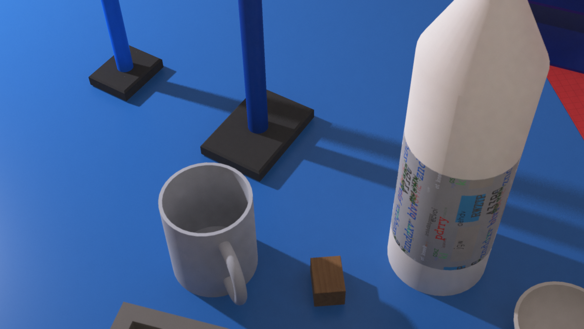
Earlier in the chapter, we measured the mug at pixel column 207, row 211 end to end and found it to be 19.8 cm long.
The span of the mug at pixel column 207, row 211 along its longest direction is 19.8 cm.
